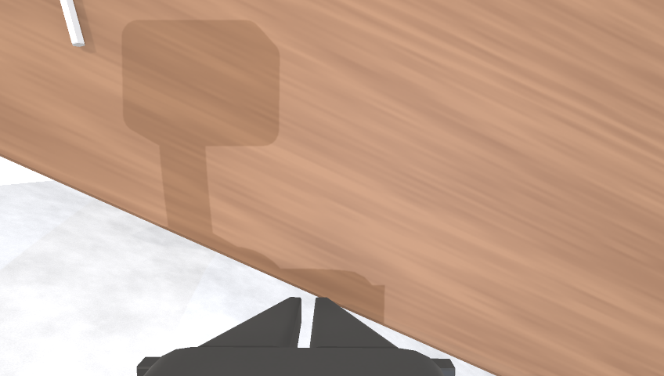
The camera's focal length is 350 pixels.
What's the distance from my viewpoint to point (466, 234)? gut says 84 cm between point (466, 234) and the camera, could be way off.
17 cm
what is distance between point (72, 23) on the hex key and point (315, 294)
16.6 cm
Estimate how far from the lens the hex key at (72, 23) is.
15.5 cm
